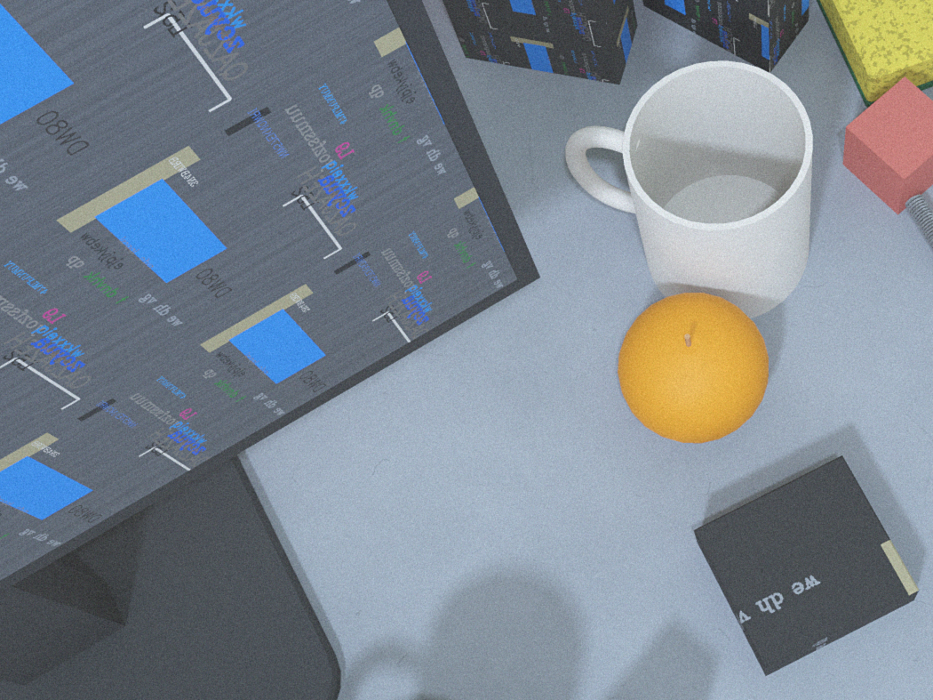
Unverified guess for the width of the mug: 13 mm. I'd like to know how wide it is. 96 mm
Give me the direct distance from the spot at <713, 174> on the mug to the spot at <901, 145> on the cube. Roughly 100 mm in a straight line.
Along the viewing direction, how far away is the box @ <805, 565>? 628 mm or so.
